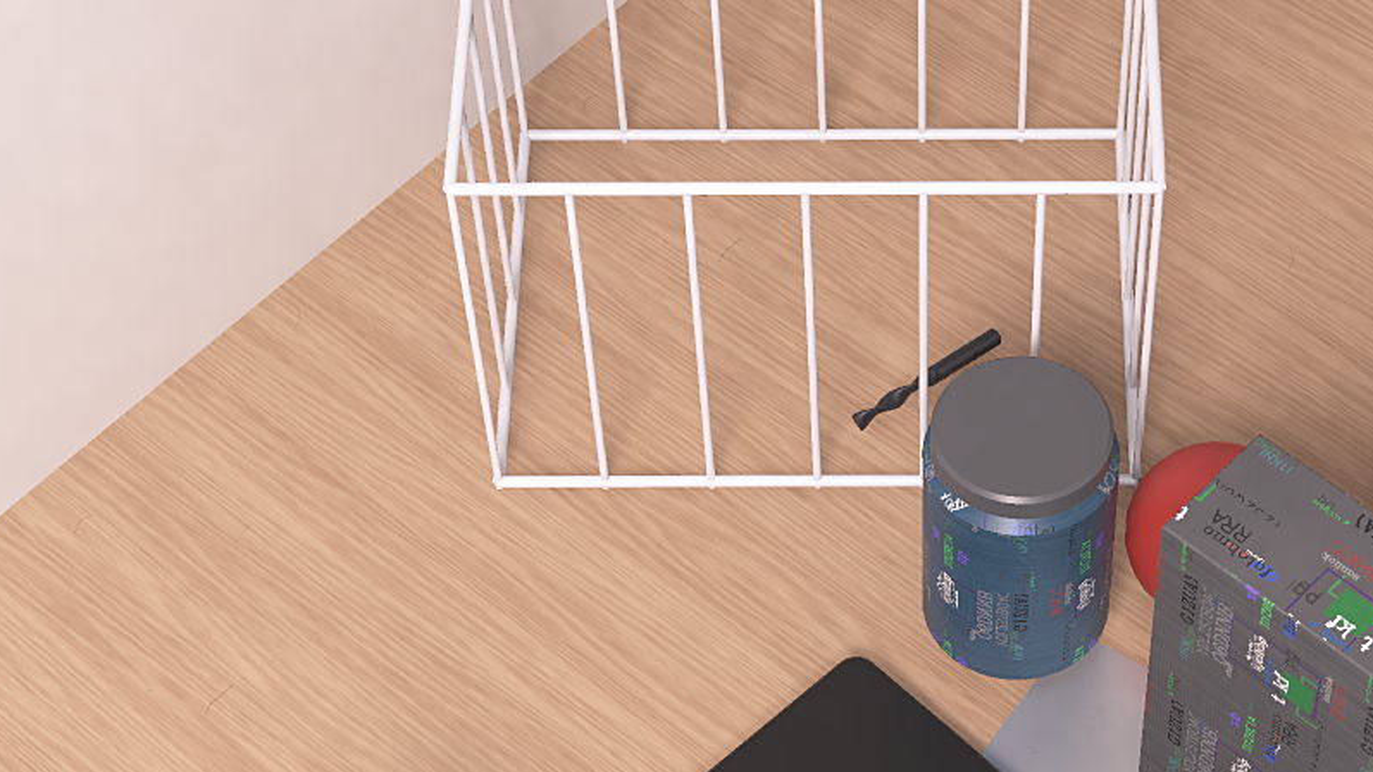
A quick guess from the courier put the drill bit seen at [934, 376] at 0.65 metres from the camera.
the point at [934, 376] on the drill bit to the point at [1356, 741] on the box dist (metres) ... 0.39
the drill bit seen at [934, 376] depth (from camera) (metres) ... 1.7
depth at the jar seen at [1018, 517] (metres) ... 1.5
